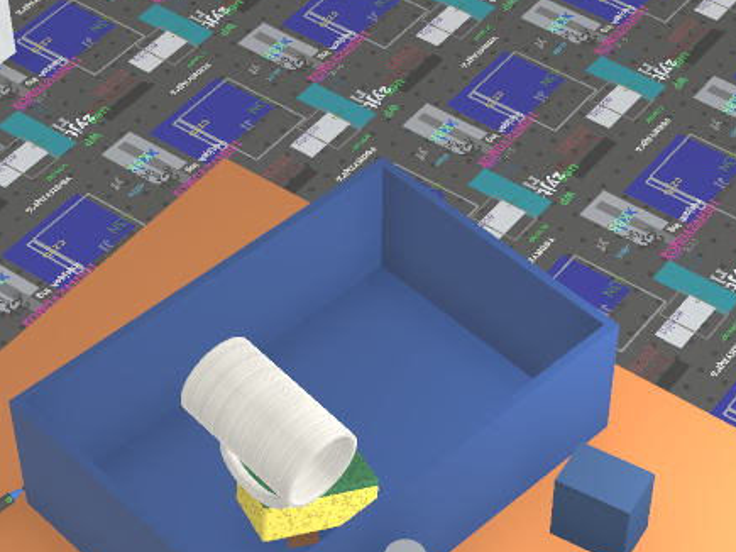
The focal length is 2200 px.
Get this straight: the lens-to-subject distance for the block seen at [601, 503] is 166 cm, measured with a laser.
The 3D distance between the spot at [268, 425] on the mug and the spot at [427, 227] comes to 32 cm.
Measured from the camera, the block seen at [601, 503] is 166 cm away.
